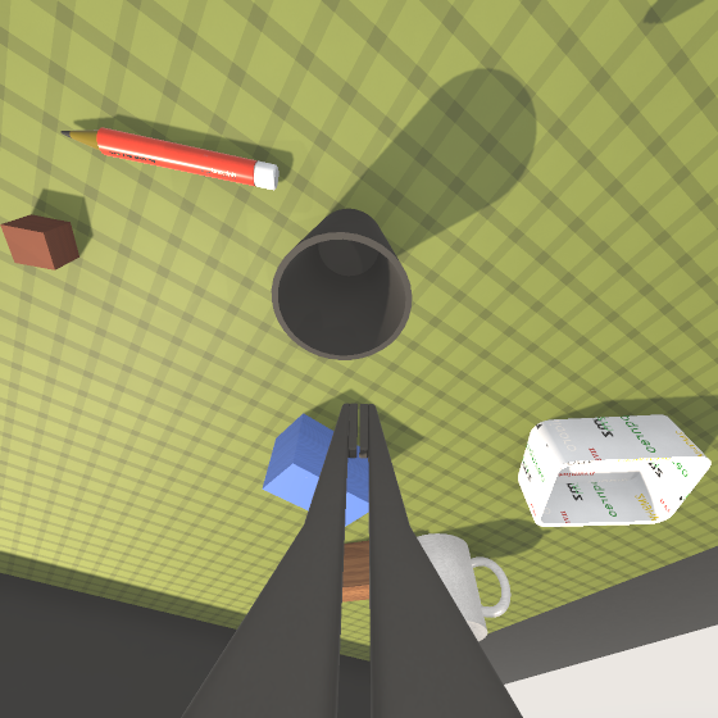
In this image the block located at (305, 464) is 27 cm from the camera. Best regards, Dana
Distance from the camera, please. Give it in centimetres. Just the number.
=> 27
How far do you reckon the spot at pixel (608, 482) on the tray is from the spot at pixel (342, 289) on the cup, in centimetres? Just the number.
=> 33.1
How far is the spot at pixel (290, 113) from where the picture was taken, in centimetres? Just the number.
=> 18.1
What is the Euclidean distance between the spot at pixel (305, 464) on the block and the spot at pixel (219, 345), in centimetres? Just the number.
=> 11.1
